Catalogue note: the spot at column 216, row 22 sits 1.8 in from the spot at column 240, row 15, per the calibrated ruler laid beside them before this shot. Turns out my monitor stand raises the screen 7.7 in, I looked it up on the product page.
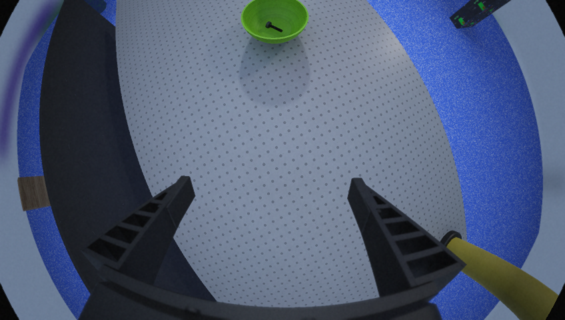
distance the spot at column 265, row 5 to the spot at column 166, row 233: 14.1 in.
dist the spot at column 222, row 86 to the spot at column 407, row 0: 70.6 in.
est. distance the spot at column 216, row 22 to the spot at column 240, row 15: 1.8 in.
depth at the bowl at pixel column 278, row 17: 11 in.
